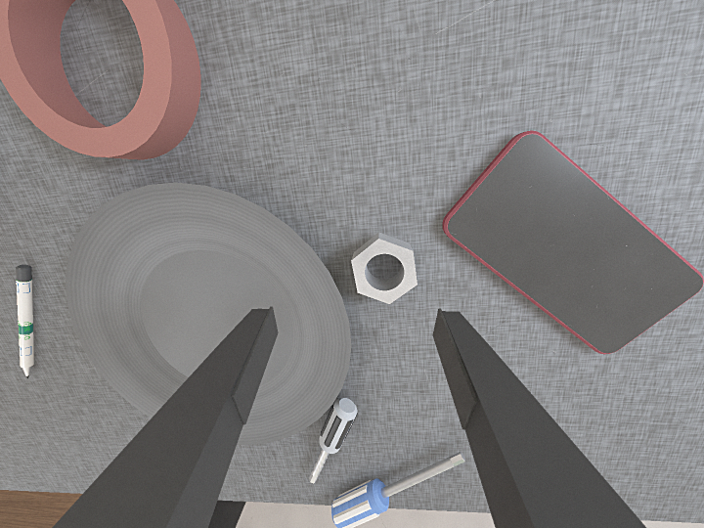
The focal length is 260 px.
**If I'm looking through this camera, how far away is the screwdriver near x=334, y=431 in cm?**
approximately 21.1 cm

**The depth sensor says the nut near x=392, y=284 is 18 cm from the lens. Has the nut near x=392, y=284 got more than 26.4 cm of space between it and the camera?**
no

